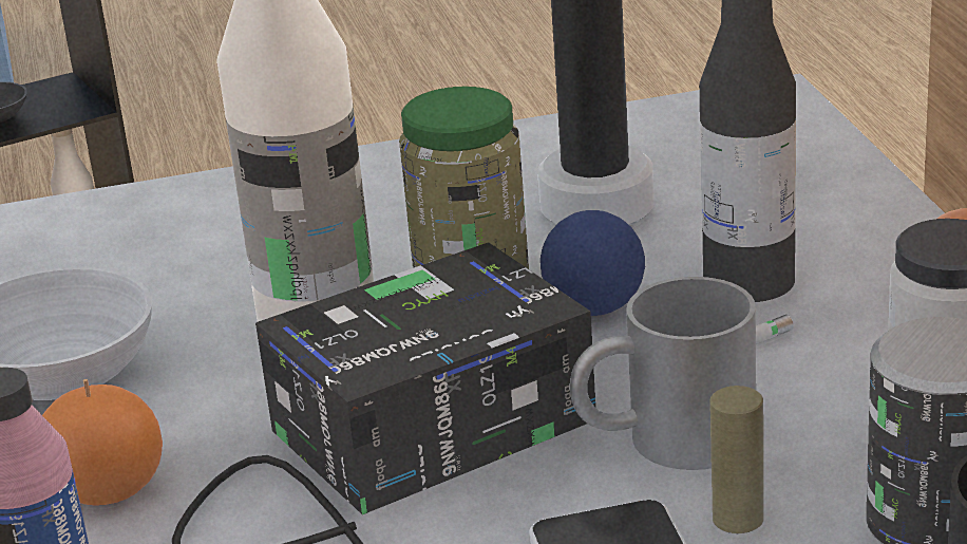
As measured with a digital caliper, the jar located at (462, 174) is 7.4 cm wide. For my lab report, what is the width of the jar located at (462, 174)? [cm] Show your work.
Physical span = 7.4 cm (from the question)
No estimate is needed, so the answer is 7.4 cm.
